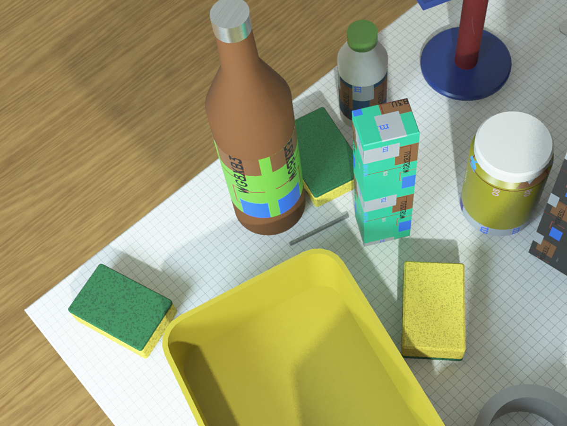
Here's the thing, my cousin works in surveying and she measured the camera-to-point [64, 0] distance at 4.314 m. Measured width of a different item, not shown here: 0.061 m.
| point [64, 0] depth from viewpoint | 4.314 m |
